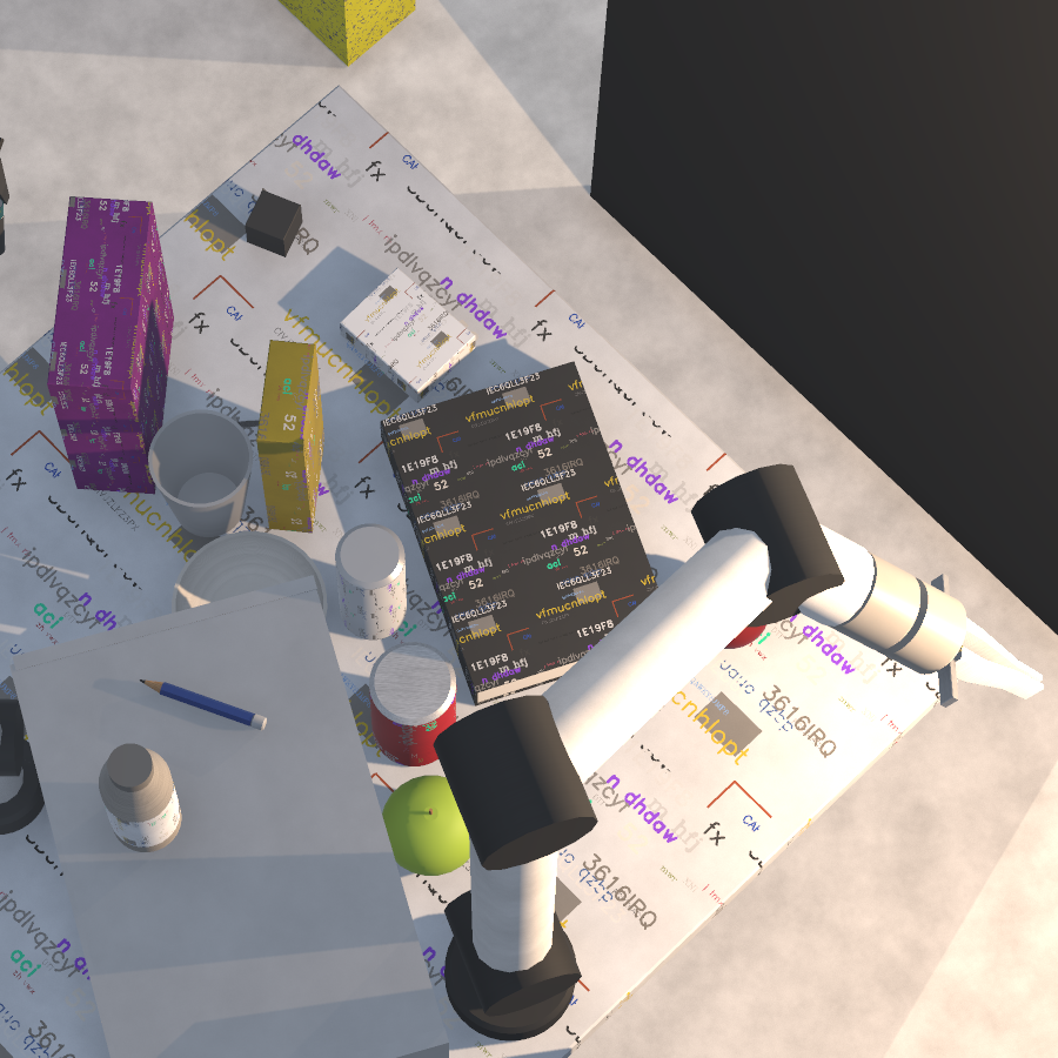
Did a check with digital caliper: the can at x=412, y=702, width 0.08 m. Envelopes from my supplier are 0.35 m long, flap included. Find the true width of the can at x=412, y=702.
0.08 m.

